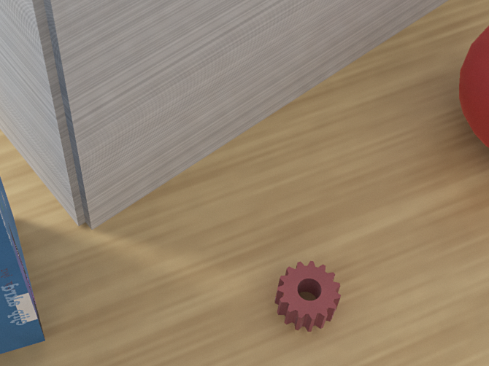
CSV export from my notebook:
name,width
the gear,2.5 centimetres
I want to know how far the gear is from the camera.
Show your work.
Actual span ≈ 2.5 cm (your figure)
Opposite edges: (278, 286), (336, 307)
Span in the image = √((336 - 278)² + (307 - 286)²) = 62 px
Focal length ≈ 930 px
Depth = focal length · actual span / span in the image = 930 · 2.5 / 62 = 37.5 cm
